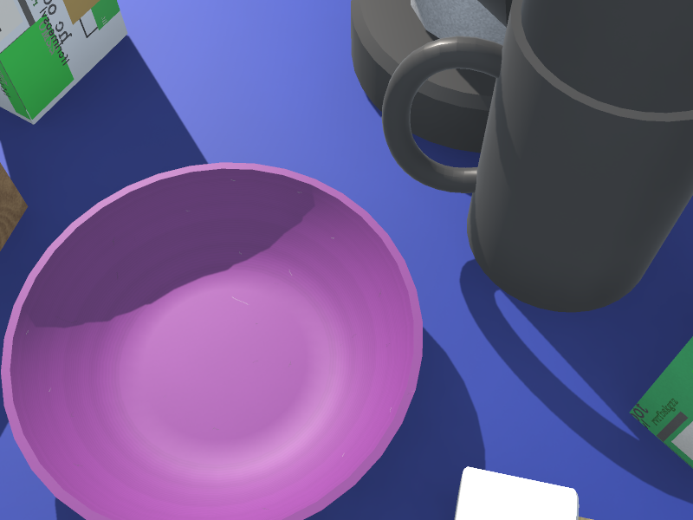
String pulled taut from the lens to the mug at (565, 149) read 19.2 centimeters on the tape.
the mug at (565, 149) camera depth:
19.2 centimeters.
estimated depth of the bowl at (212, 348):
24.5 centimeters.
